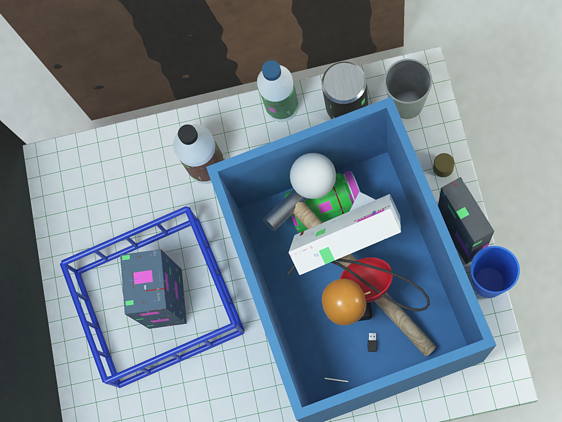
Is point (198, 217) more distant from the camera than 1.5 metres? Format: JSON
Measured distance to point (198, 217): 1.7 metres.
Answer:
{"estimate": true}
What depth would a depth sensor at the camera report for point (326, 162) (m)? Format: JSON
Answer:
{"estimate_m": 1.5}
